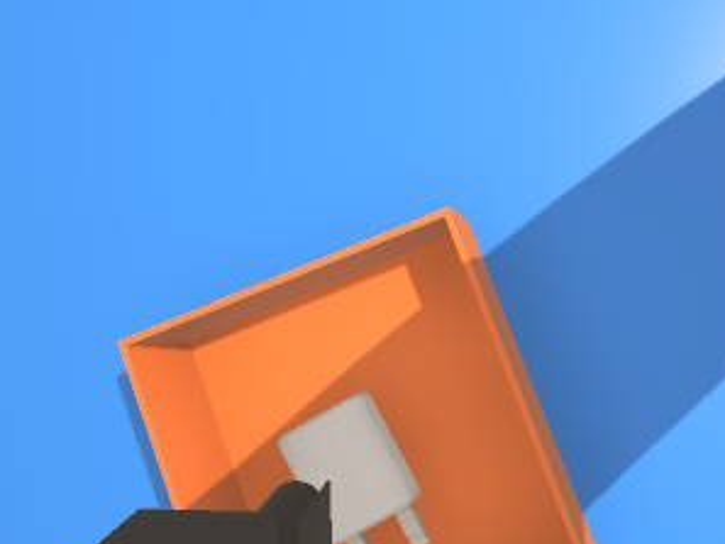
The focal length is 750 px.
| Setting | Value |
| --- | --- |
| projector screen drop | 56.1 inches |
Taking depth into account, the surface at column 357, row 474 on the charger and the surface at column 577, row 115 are 6.5 inches apart.
